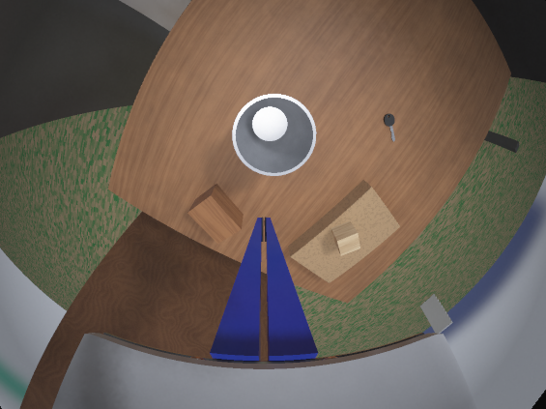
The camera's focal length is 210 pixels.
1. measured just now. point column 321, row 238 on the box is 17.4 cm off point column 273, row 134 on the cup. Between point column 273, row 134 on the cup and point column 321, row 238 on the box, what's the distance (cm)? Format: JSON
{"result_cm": 17.4}
